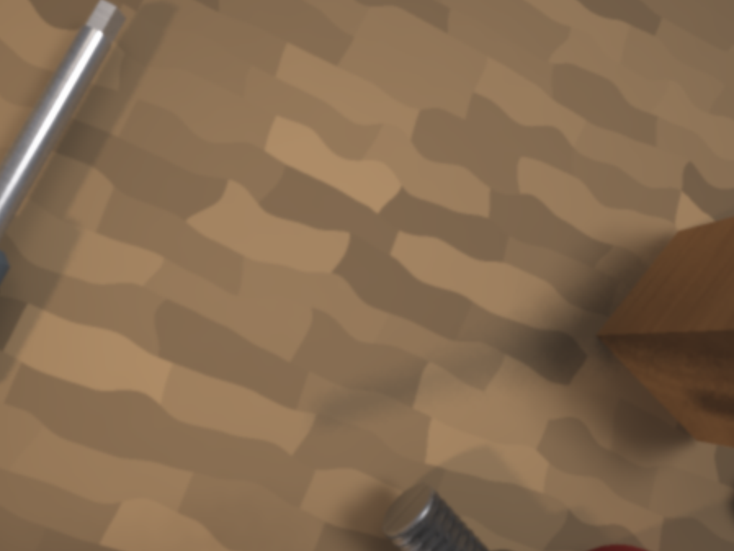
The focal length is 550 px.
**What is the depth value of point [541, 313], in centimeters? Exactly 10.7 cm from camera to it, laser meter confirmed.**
10.7 cm

